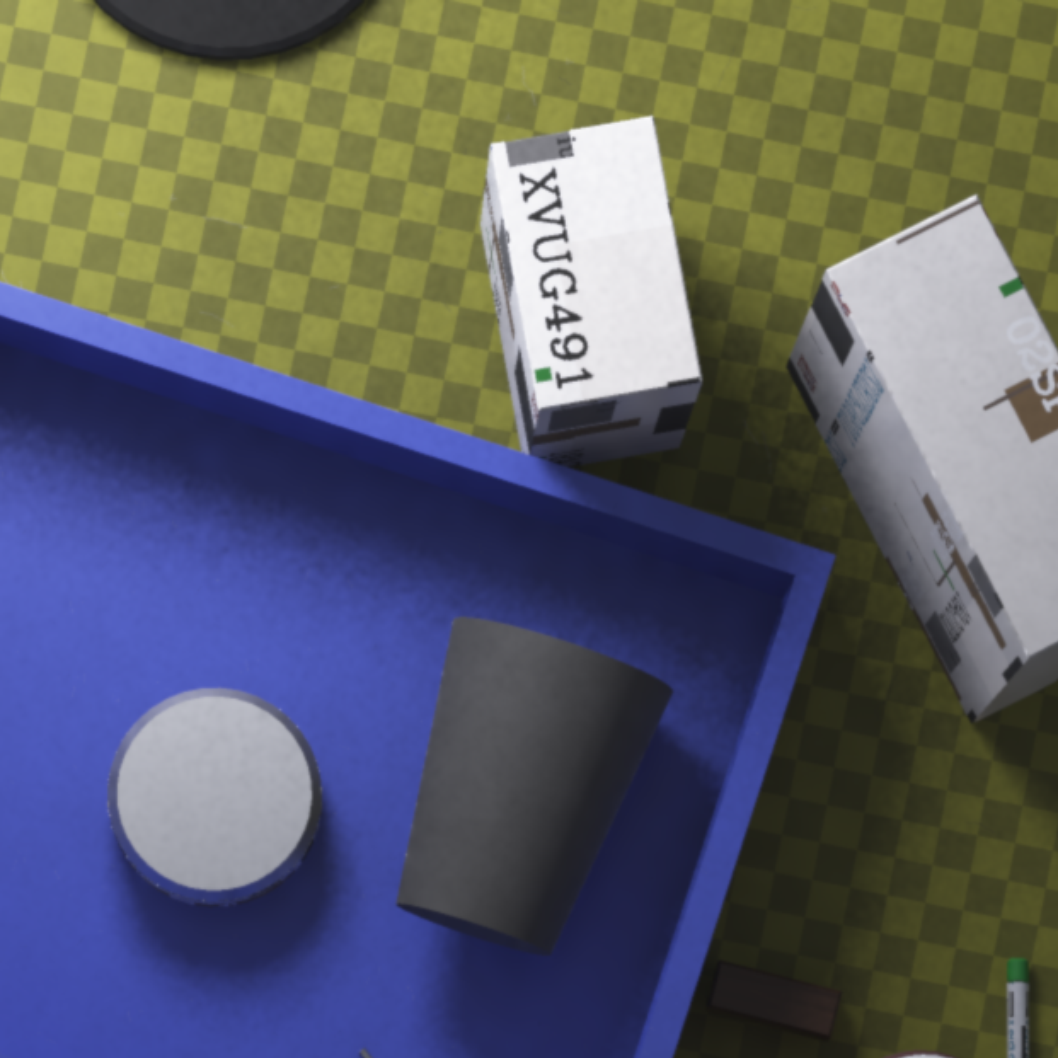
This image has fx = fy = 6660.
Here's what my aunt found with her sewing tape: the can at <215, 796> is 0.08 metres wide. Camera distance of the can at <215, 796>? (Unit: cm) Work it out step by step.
Real size: about 8.0 cm (as stated)
Opposite edges: (108, 797), (321, 797)
Apparent size = 321 - 108 = 213 px
Depth = focal length * real size / apparent size = 6660 * 8.0 / 213 = 250.1 cm
